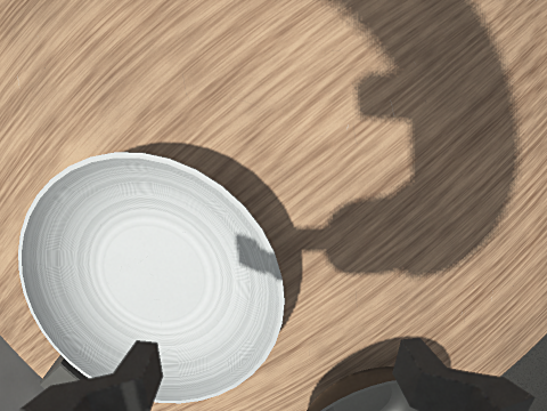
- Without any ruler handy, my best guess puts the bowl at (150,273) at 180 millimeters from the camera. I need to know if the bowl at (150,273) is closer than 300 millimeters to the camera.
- Yep.
